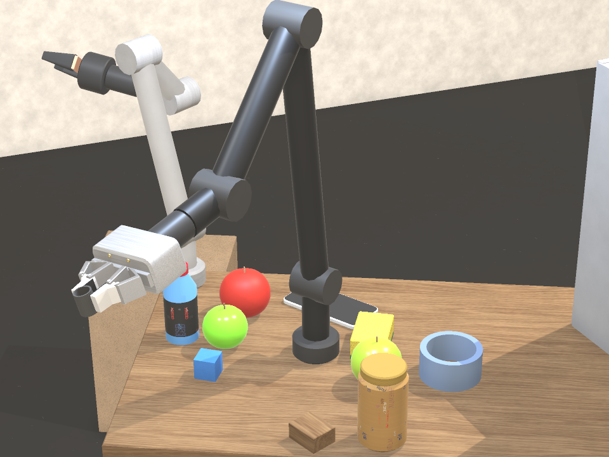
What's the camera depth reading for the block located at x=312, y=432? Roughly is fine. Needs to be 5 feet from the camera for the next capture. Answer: around 6 feet
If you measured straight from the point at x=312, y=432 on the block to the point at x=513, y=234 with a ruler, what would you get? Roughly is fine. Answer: around 9 feet
